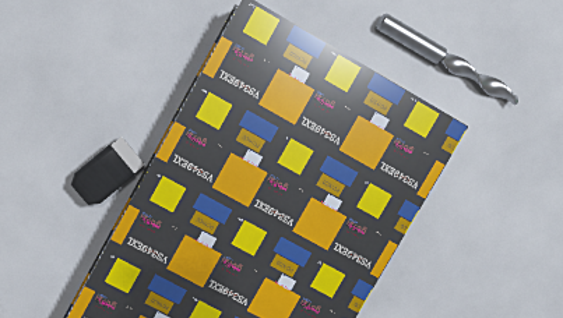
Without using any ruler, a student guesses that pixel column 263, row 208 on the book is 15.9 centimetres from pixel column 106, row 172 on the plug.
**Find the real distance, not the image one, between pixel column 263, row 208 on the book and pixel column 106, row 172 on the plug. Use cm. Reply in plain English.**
Roughly 9.4 centimetres in a straight line.

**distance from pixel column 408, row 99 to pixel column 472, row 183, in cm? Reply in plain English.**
approx 8.6 centimetres

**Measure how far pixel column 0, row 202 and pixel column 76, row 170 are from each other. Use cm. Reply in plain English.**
roughly 5.1 centimetres

